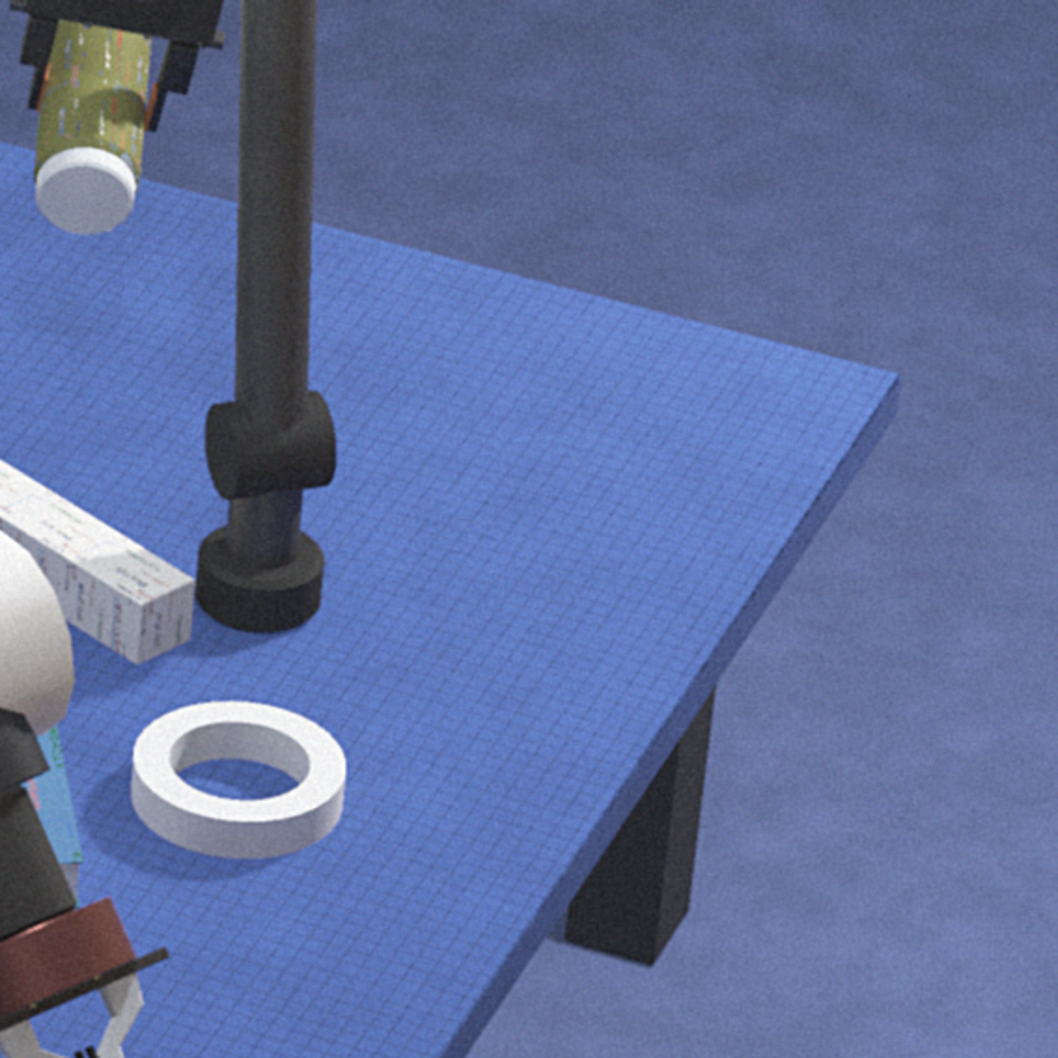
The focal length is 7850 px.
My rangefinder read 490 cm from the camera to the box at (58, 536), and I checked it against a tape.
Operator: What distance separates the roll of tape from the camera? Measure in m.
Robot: 4.68 m
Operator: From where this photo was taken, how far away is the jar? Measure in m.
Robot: 5.04 m
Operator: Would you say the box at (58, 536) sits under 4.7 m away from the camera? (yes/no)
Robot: no
